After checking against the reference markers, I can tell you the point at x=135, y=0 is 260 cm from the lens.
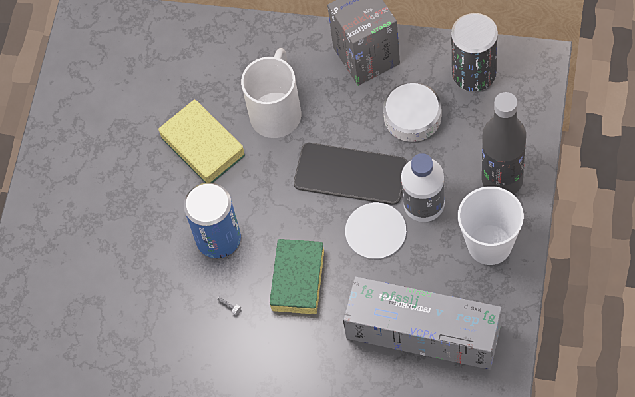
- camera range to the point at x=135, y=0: 260 cm
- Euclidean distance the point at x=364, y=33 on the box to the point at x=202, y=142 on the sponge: 28 cm
